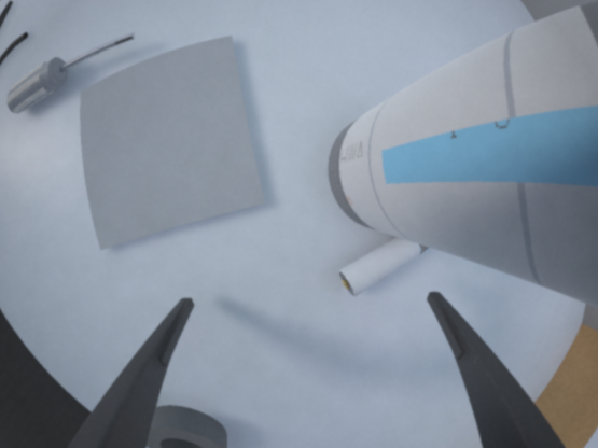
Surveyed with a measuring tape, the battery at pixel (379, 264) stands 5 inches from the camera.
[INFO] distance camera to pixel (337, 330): 6 inches
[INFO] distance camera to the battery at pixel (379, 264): 5 inches
